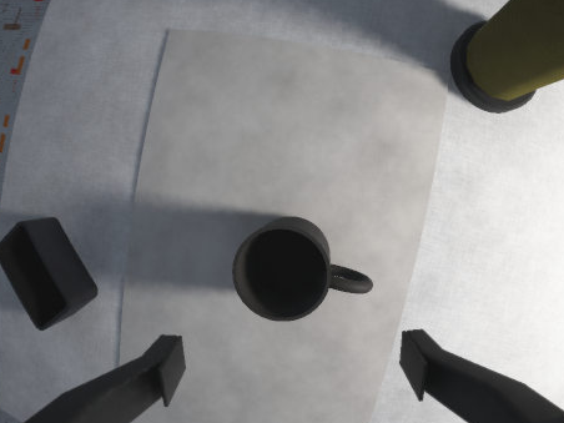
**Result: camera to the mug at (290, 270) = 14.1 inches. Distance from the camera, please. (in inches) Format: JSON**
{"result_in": 14.1}

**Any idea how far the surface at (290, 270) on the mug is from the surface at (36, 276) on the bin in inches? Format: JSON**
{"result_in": 11.4}

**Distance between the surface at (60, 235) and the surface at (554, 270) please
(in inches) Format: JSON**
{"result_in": 20.6}

